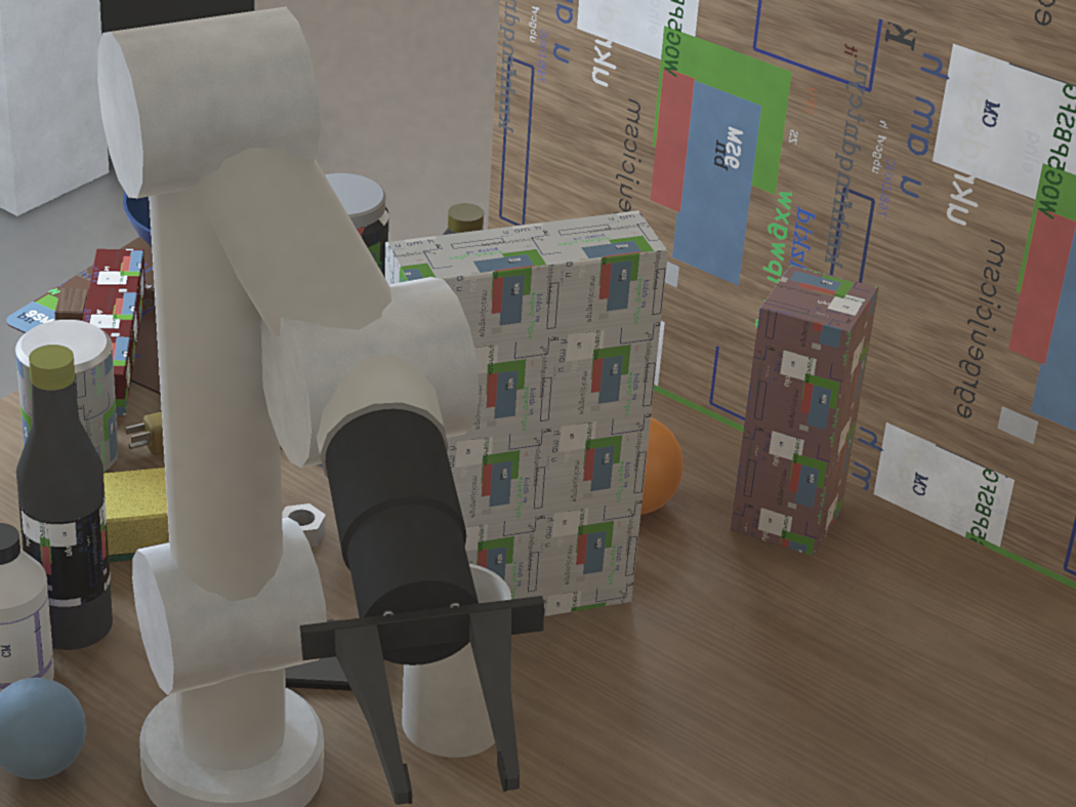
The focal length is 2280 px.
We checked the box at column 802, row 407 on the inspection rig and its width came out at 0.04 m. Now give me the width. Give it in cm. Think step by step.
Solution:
Physical size = 4.0 cm (your figure)
There's nothing to calculate: the width is 4.0 cm.
